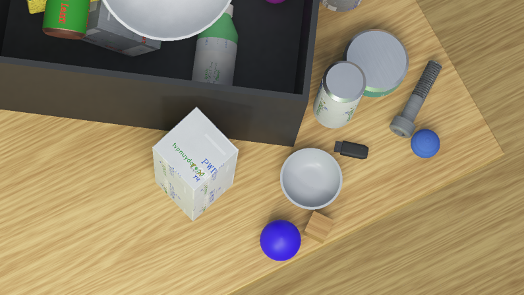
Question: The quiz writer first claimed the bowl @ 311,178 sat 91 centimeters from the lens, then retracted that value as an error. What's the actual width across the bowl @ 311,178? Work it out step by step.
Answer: Distance from the camera ≈ 173.7 cm
Edges: (280, 178), (342, 178)
Span in the image = 342 - 280 = 62 px
Focal length ≈ 1370 px
Physical span = distance from the camera · span in the image / focal length = 173.7 · 62 / 1370 = 7.9 cm
